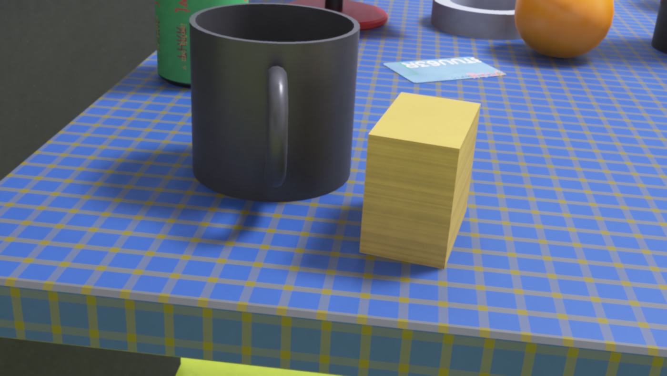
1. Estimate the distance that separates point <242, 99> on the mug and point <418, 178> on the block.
10.1 cm
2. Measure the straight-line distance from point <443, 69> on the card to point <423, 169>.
31.9 cm
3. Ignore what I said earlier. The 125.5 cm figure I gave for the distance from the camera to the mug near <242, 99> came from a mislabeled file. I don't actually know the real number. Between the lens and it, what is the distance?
39.6 cm
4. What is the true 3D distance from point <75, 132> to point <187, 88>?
10.9 cm
